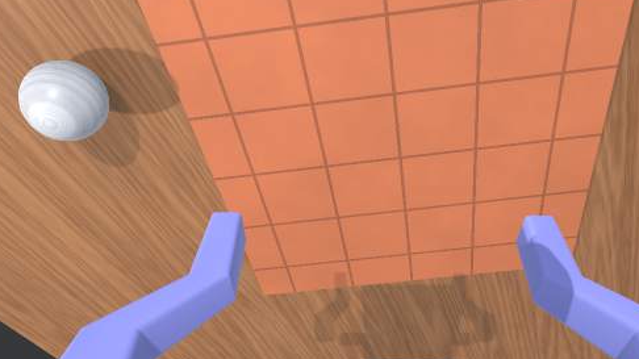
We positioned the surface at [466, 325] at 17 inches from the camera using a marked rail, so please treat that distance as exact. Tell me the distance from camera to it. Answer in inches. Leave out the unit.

17

